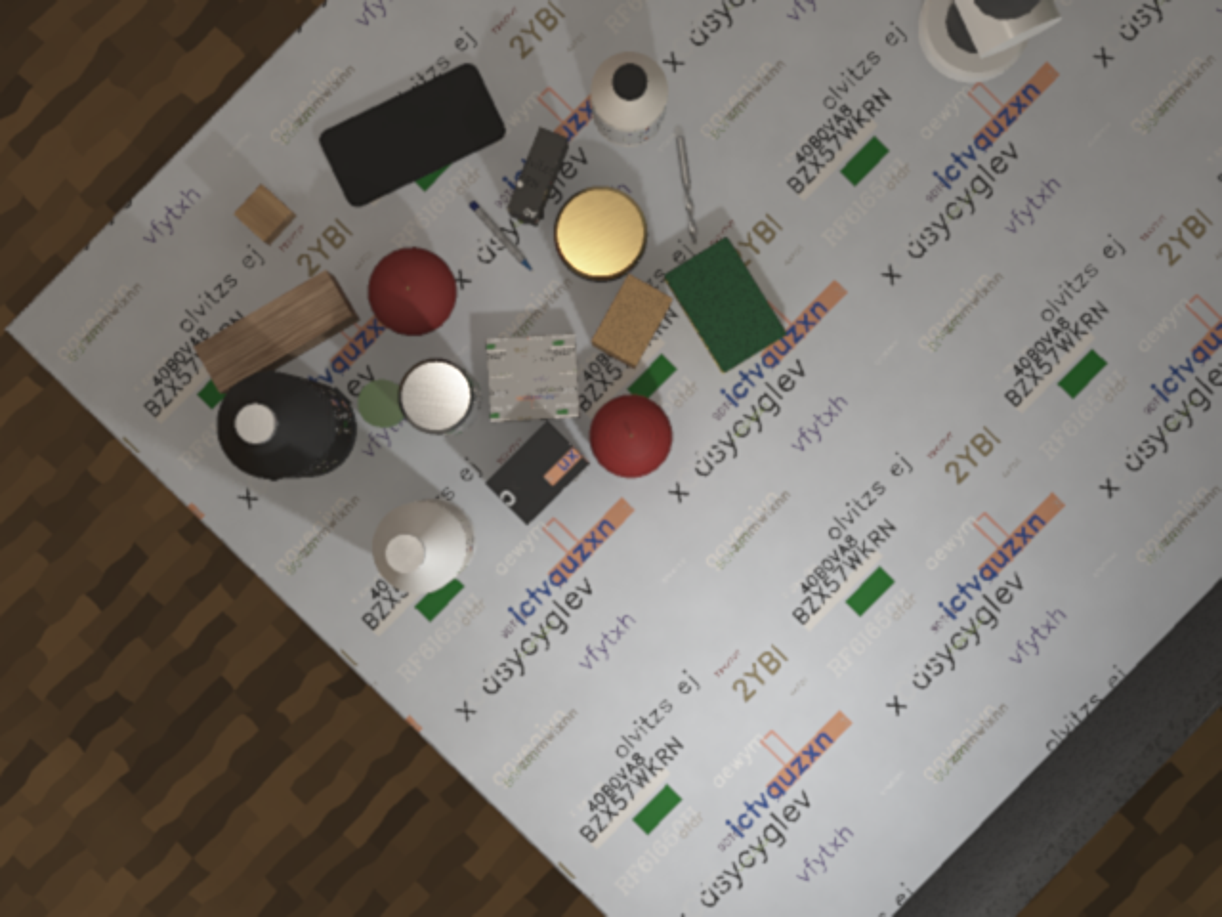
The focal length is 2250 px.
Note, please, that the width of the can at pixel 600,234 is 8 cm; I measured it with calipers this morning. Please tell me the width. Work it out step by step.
Physical size = 8.0 cm, as given
Answer: 8.0 cm
